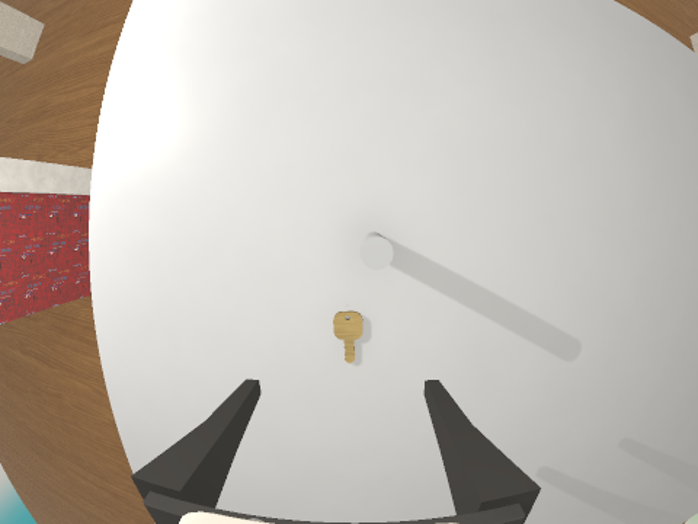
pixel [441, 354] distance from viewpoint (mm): 249
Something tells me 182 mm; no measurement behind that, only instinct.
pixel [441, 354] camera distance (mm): 249
